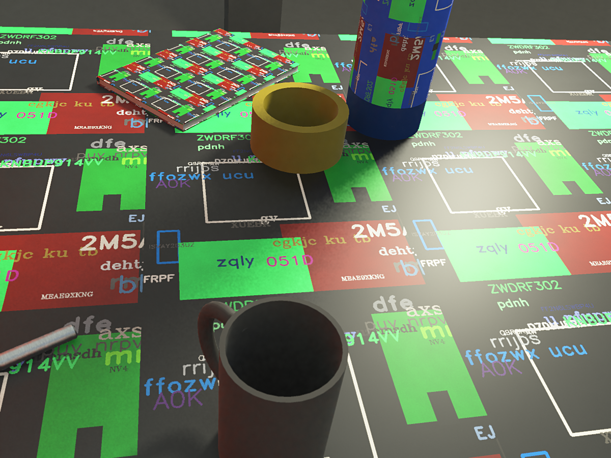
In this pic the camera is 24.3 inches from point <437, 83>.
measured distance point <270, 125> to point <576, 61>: 17.1 inches.
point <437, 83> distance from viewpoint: 24.3 inches.
